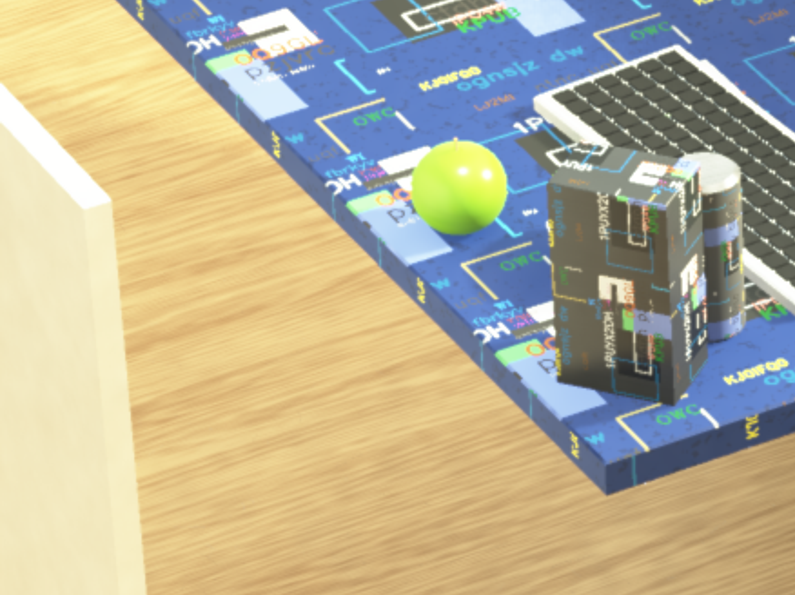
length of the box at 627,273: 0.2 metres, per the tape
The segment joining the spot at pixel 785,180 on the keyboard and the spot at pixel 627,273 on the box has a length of 0.3 metres.
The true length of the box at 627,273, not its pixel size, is 0.2 metres.
